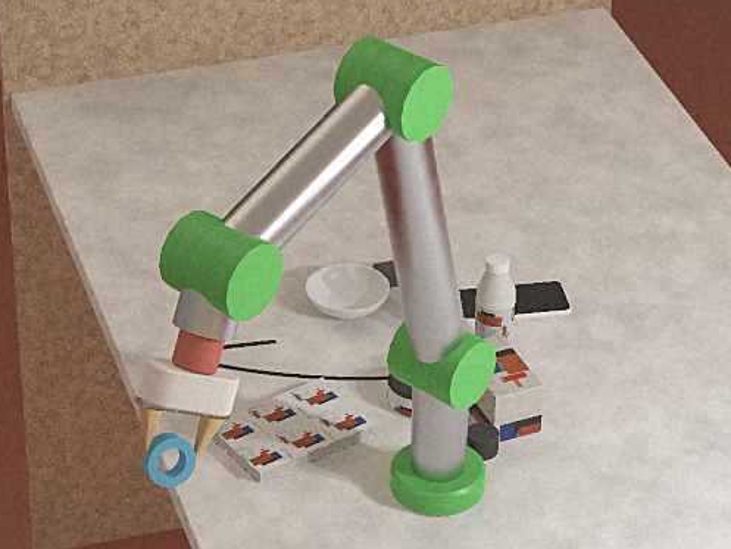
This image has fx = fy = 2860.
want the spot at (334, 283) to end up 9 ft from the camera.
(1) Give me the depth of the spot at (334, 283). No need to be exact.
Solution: The distance from the camera to the spot at (334, 283) is 12 ft.
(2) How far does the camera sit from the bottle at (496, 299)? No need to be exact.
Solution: The bottle at (496, 299) is at a depth of 12 ft.
